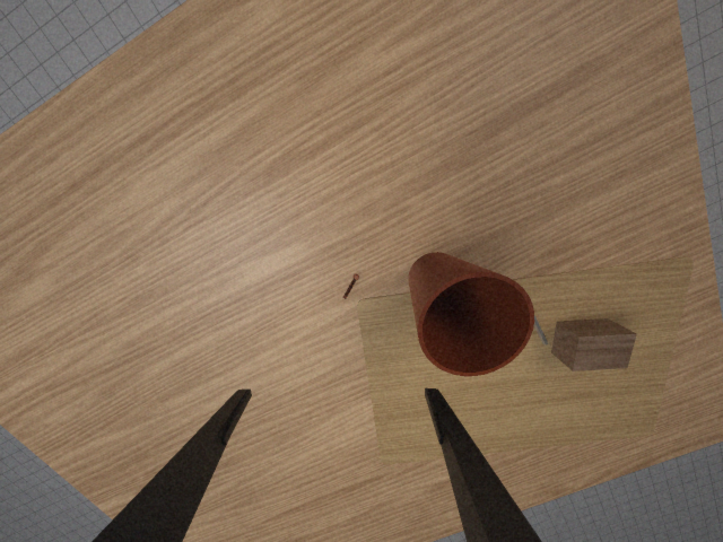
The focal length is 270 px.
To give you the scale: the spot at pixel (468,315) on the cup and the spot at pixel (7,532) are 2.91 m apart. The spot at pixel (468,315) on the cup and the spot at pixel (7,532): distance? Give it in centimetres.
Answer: 291
